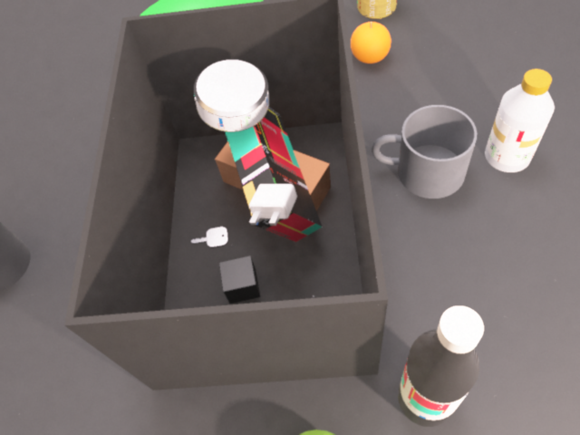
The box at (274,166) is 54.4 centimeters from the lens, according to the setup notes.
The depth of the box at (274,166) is 54.4 centimeters.
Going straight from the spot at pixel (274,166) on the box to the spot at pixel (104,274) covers 19.8 centimeters.
